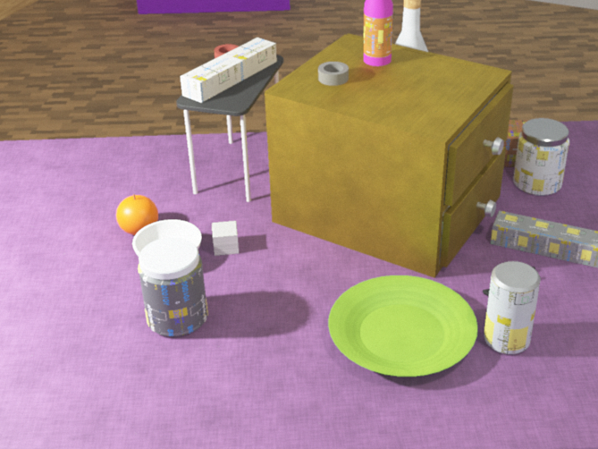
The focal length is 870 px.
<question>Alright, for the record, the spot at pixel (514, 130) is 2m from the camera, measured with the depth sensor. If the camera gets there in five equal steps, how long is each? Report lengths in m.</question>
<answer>0.4m</answer>
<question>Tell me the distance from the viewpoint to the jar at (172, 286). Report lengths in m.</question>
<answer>1.51m</answer>
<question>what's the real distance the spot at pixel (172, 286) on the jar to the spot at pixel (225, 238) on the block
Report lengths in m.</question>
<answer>0.26m</answer>
